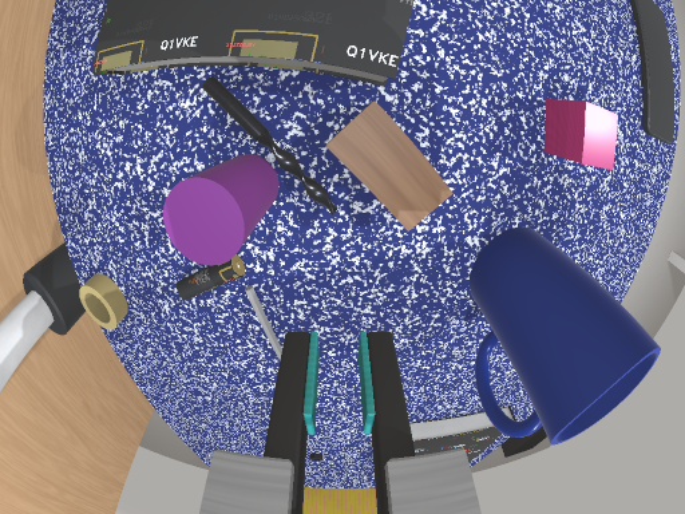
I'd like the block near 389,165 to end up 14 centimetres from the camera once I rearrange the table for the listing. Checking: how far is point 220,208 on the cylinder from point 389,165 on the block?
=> 7.4 centimetres
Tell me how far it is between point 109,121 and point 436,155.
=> 20 centimetres
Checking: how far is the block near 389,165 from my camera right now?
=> 11.3 centimetres
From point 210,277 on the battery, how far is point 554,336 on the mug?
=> 17.9 centimetres
